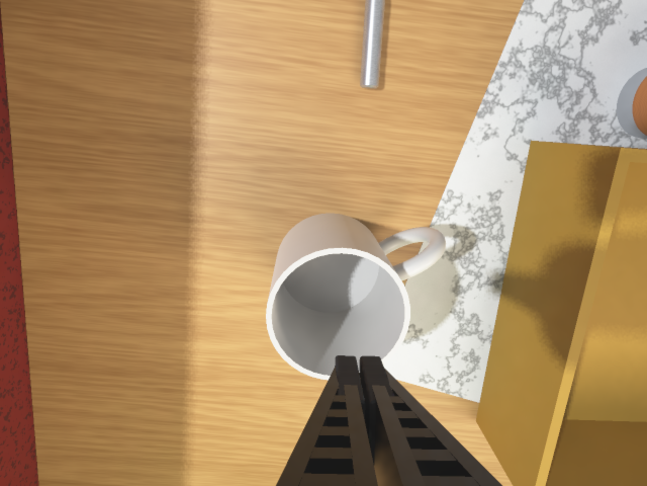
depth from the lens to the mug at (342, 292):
32 cm
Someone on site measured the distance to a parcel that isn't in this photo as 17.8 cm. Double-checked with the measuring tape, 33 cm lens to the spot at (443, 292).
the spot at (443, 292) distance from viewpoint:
33 cm
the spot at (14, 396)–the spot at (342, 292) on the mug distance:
25.9 cm
